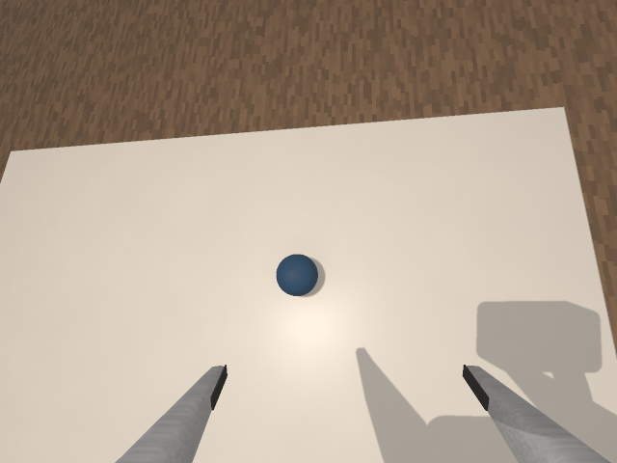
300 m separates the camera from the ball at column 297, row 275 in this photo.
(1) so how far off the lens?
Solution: 300 m can't be right. It looks like about 305 millimetres.
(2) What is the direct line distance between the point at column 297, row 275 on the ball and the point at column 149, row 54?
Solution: ~1909 millimetres
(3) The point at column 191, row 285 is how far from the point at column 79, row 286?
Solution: ~152 millimetres
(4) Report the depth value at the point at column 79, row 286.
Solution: ~397 millimetres
